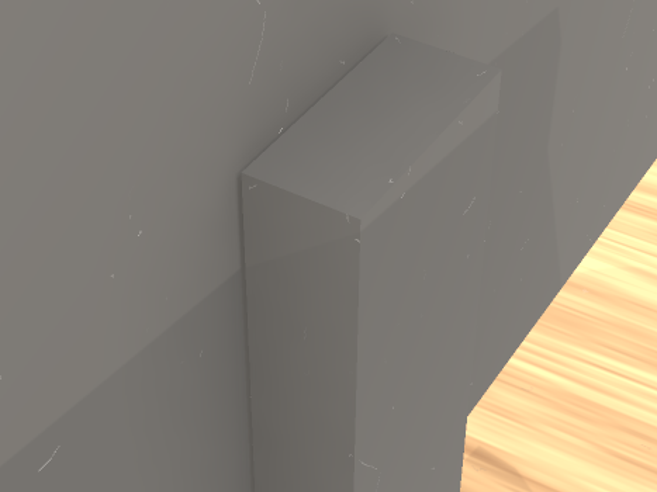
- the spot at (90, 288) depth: 23.8cm
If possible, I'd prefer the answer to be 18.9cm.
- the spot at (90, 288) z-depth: 23.8cm
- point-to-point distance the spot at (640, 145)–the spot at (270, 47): 29.1cm
